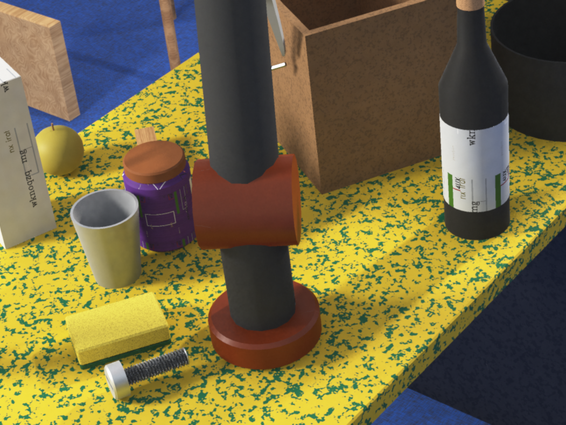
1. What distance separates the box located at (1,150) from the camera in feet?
Approx. 5.5 feet
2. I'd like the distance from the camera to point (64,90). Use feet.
Approx. 12 feet
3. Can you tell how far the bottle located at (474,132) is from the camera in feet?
Approx. 5.2 feet
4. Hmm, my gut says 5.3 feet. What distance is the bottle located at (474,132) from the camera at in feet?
Approx. 5.2 feet
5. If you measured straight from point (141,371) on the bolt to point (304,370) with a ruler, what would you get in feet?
Approx. 0.6 feet
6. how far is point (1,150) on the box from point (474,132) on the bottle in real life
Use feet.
Approx. 1.8 feet
